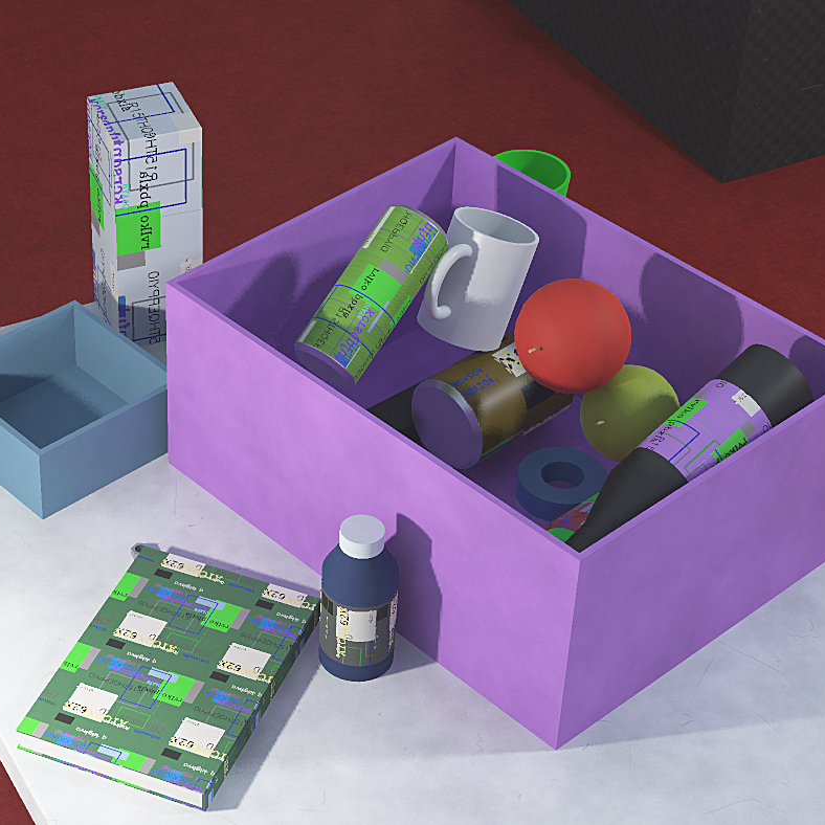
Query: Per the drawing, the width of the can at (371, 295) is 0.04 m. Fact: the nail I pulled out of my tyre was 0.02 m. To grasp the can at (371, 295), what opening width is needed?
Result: 0.04 m
